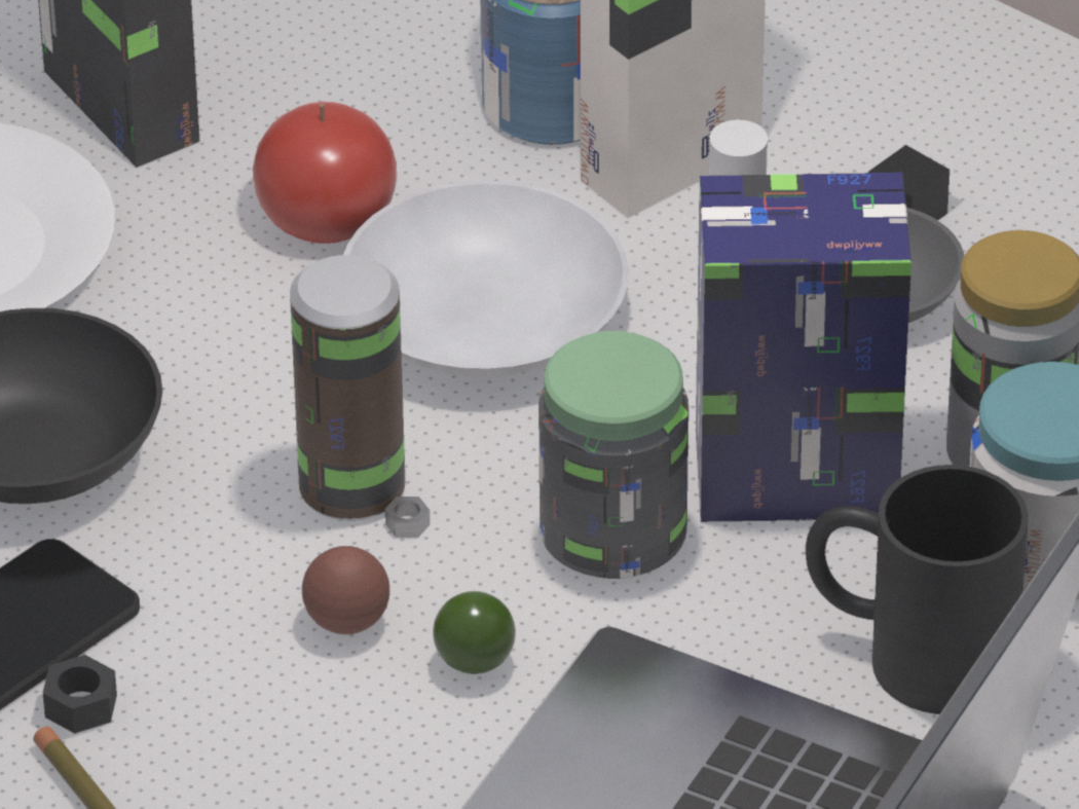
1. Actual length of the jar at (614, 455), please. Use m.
0.12 meters
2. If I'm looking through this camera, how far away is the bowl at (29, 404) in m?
2.86 meters
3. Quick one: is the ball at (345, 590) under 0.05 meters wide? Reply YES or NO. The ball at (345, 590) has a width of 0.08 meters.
NO
